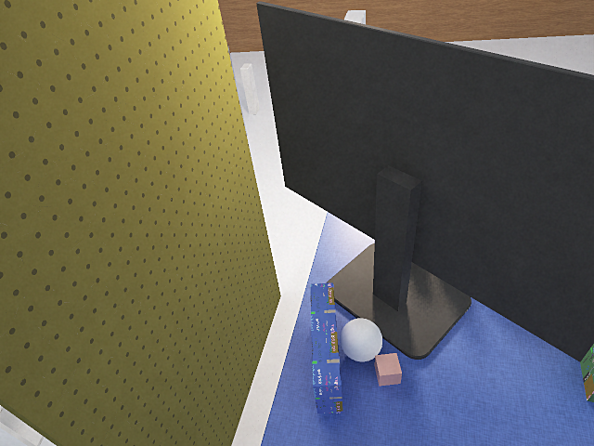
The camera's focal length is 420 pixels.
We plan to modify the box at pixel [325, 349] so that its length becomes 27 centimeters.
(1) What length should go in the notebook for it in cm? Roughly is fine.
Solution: 19 centimeters
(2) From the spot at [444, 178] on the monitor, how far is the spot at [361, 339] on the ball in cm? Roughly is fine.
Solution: 27 centimeters
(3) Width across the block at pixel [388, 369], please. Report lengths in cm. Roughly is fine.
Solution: 4 centimeters
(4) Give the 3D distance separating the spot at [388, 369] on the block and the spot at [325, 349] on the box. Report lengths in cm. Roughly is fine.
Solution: 11 centimeters
